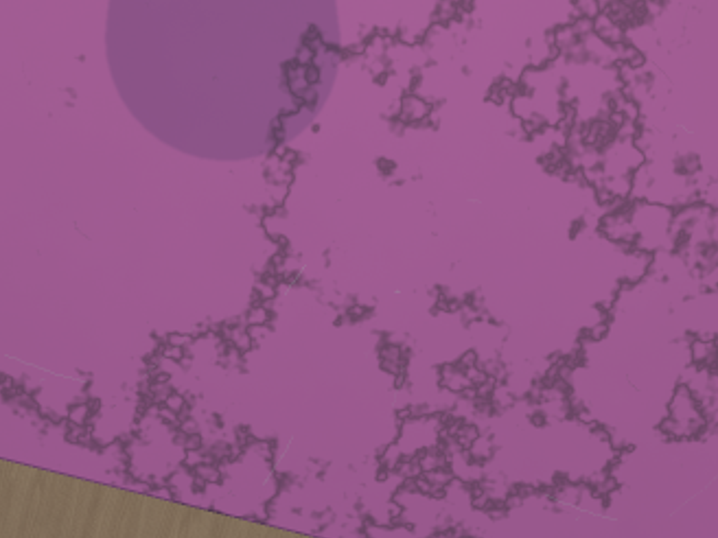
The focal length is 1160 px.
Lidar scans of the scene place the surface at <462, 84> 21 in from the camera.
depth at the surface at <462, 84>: 21 in
